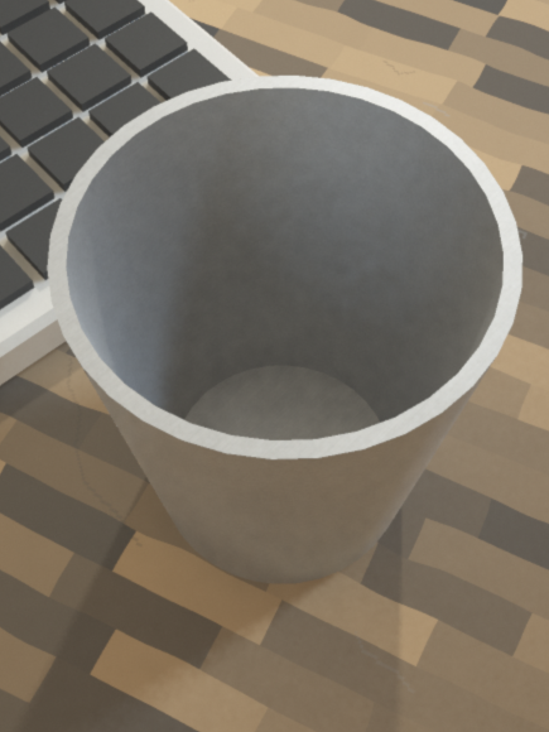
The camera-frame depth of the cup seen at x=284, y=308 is 25.2 centimeters.
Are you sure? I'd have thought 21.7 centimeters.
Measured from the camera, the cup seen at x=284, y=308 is 25.2 centimeters away.
